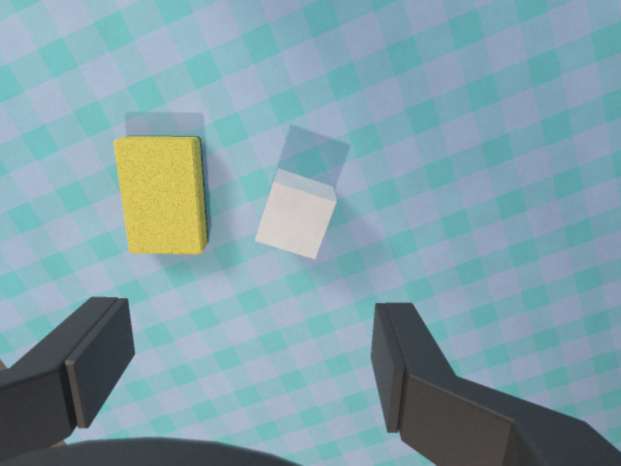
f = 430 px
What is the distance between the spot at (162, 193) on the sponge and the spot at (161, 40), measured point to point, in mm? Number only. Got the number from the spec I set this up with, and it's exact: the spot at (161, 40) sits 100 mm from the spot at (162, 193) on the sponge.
100

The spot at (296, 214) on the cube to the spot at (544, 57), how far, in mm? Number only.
196

